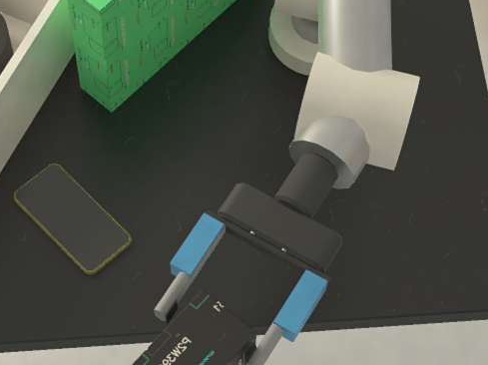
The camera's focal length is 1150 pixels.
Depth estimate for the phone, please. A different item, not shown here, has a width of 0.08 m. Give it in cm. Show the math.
Real size ≈ 6.8 cm
Opposite edges: (52, 238), (92, 198)
Apparent size = √((92 - 52)² + (238 - 198)²) = 57 px
Depth = focal length × real size / apparent size = 1150 × 6.8 / 57 = 137.2 cm
